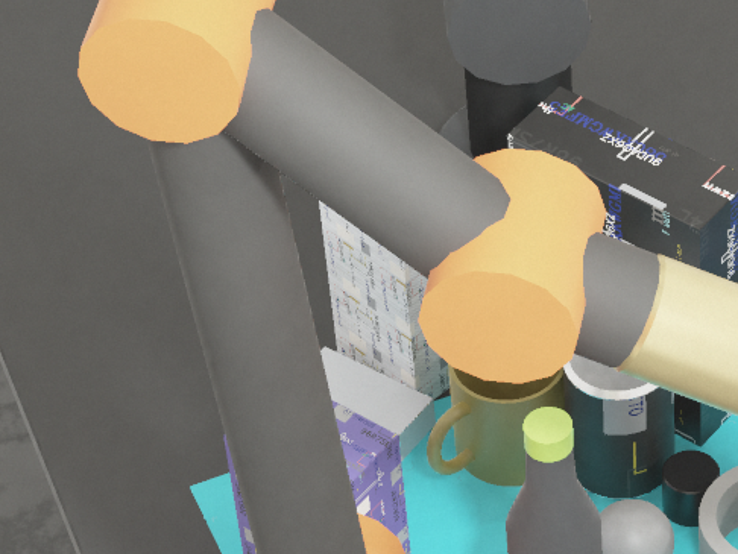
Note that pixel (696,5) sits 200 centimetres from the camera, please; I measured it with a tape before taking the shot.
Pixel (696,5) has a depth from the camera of 200 centimetres.
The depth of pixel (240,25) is 127 centimetres.
